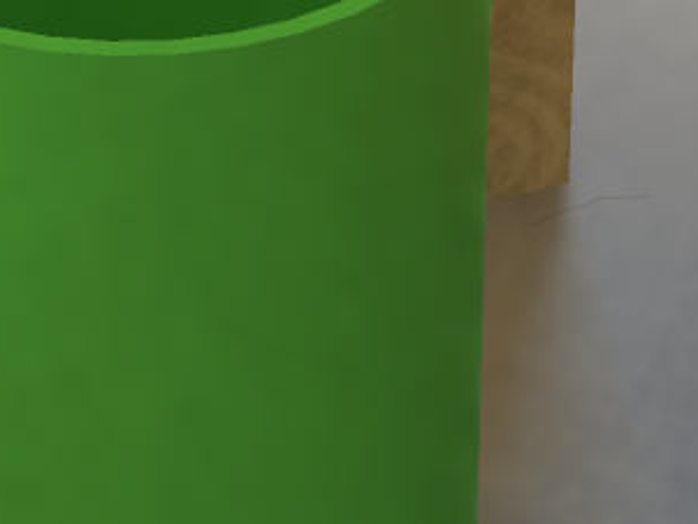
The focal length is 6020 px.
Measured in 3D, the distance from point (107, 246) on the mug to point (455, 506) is 7.8 centimetres.
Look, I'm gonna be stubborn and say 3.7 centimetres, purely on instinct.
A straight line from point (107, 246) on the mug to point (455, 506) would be 7.8 centimetres long.
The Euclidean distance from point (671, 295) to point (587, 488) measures 4.6 centimetres.
